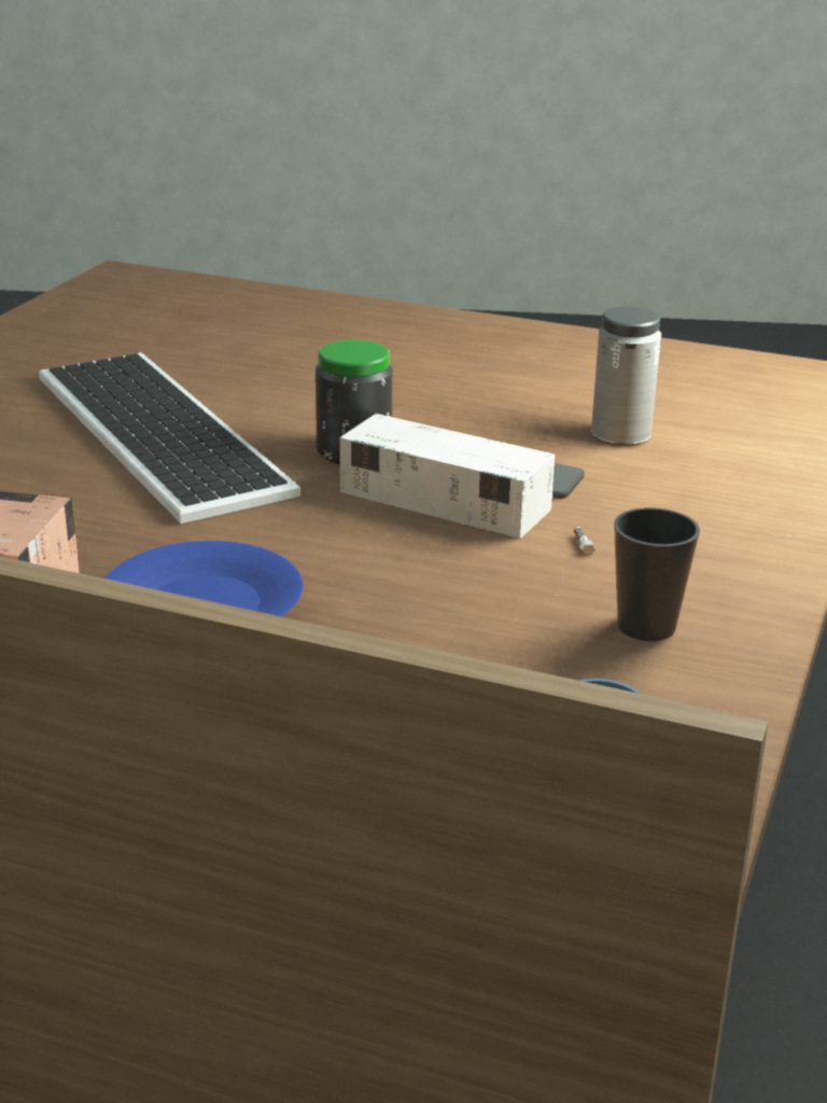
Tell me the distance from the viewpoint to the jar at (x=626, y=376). 1.63 metres.
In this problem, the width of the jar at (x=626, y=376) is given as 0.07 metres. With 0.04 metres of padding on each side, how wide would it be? 0.15 metres.
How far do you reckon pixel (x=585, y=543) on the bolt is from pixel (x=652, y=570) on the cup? 0.19 metres.
